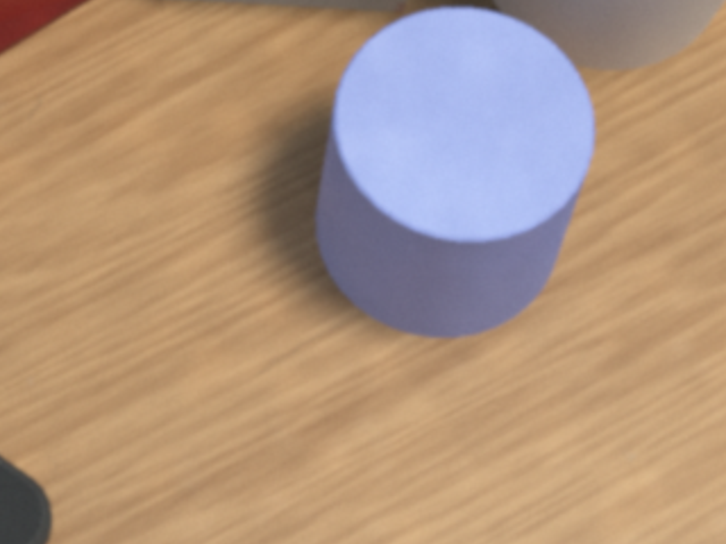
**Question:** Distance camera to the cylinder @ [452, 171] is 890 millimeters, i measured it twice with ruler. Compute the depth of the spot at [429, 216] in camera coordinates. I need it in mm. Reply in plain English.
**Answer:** The spot at [429, 216] sits 884 millimeters from the camera.

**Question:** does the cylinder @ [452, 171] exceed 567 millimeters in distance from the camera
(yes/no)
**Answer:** Yes.

